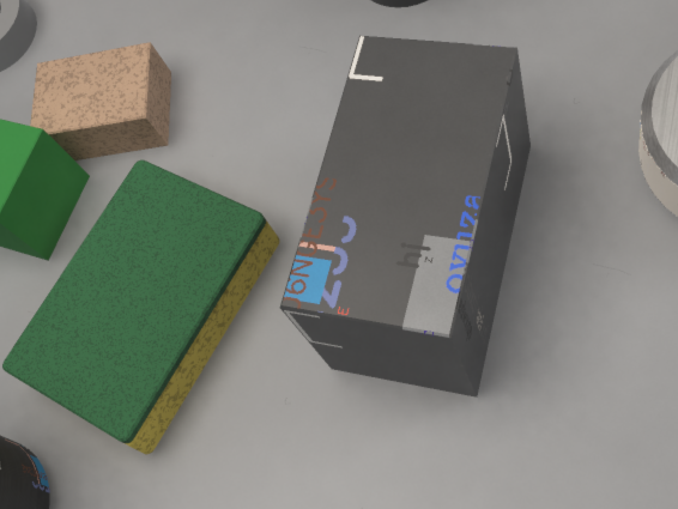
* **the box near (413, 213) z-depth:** 35.9 cm.
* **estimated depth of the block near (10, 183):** 44.8 cm.
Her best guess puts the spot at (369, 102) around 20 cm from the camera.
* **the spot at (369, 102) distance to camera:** 38.2 cm.
